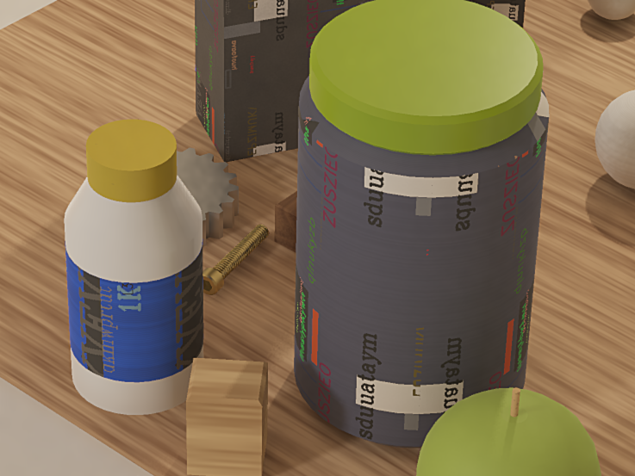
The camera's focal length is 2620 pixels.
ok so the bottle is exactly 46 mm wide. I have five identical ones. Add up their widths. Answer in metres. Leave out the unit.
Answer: 0.23
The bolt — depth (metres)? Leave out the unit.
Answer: 0.977
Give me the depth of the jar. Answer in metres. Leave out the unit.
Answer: 0.839
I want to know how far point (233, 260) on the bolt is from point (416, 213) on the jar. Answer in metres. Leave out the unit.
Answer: 0.155
